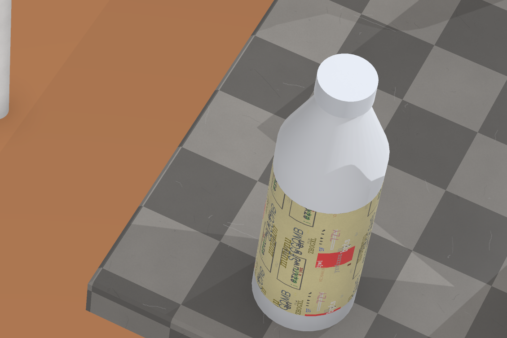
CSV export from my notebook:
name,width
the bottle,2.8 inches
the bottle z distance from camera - 57.1 inches.
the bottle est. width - 2.8 inches.
